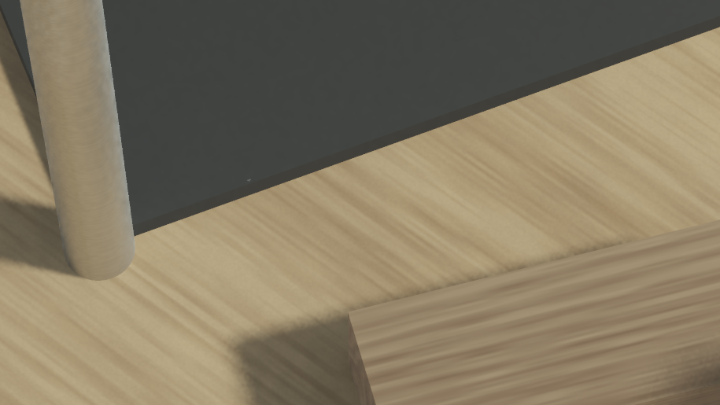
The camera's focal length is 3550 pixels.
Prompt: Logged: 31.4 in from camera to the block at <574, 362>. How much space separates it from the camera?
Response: Depth: 31.4 in.

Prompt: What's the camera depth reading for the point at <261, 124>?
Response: It's 33.5 in away.

